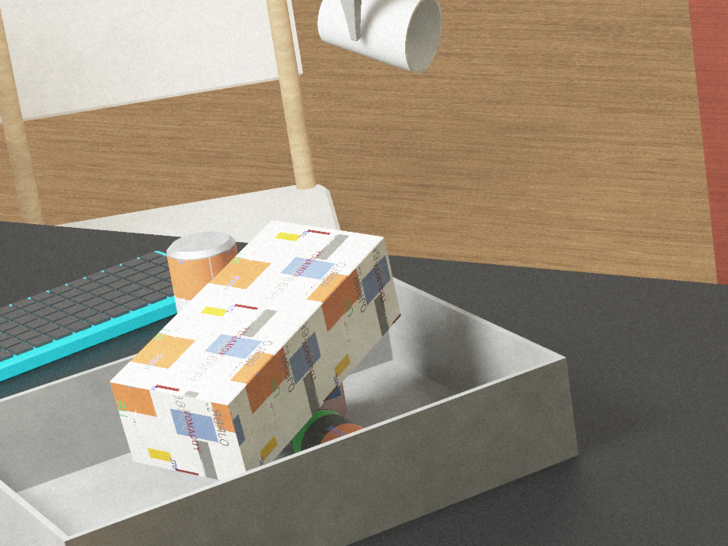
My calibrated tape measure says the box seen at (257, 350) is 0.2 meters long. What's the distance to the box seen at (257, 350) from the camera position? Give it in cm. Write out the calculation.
Real size = 20.0 cm, as given
Edge pixels: (148, 464), (376, 236)
Size in pixels = sqrt((376 - 148)^2 + (464 - 236)^2) = 322 px
Focal length ≈ 2400 px
Distance from the camera = focal length * real size / size in pixels = 2400 * 20.0 / 322 = 149.1 cm
